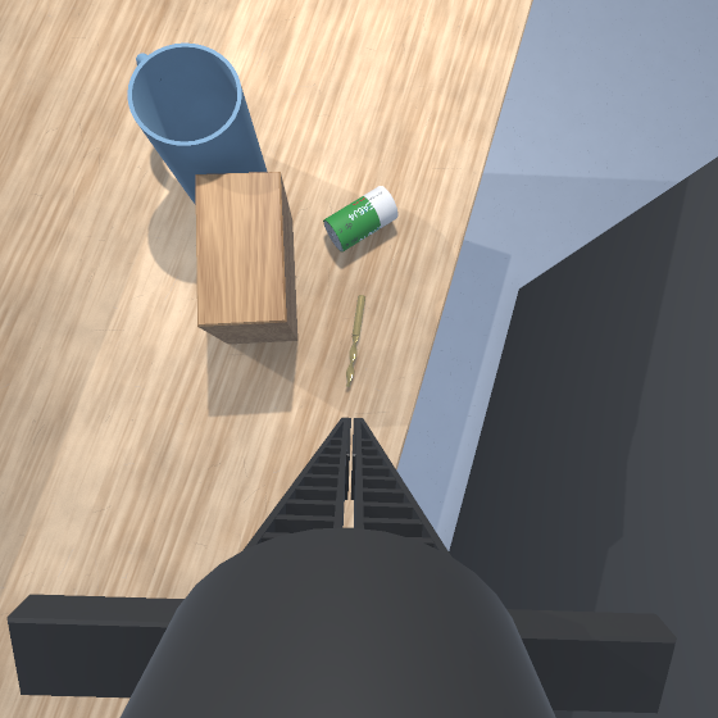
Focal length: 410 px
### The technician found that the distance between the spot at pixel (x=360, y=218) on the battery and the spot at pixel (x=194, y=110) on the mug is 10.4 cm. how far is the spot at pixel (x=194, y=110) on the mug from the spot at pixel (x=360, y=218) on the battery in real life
10.4 cm

